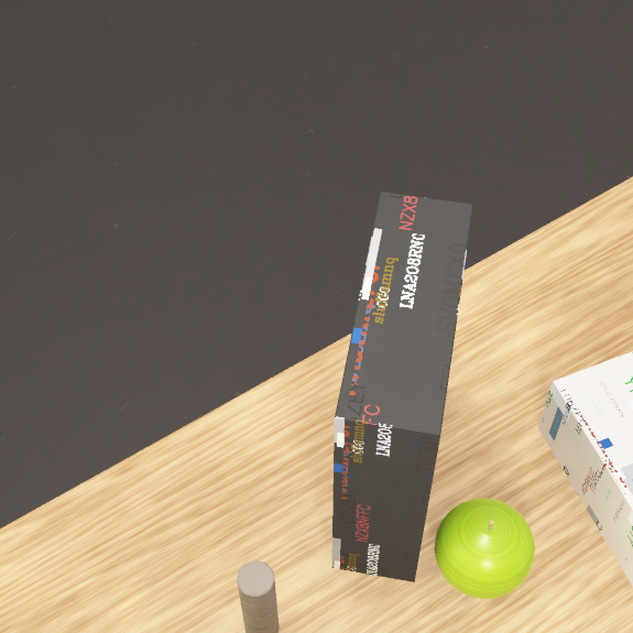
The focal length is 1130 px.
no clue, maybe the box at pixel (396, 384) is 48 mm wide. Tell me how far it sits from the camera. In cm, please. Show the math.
Physical size ~ 5.8 cm
Edge pixels: (342, 378), (446, 393)
Size in pixels = sqrt((446 - 342)**2 + (393 - 378)**2) = 105 px
Depth = focal length * physical size / size in pixels = 1130 * 5.8 / 105 = 62.4 cm
